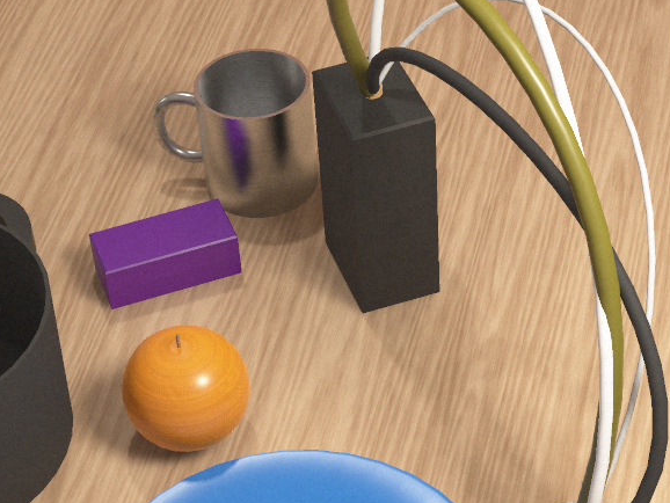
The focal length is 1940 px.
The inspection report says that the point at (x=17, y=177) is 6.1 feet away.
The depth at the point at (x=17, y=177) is 6.1 feet.
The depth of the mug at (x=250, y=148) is 5.7 feet.
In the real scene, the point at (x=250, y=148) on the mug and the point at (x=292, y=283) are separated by 0.4 feet, point to point.
